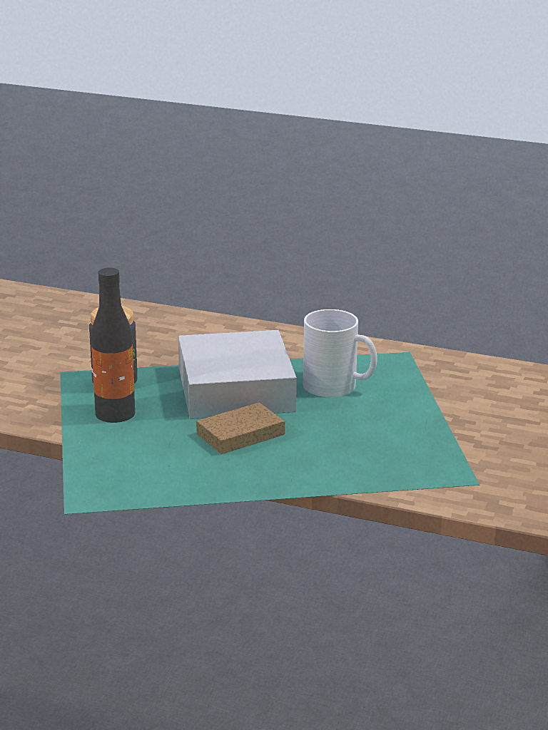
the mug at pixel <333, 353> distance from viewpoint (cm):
218
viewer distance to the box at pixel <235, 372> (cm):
216
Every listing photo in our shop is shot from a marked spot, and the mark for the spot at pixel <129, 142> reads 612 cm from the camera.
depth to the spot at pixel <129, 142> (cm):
612
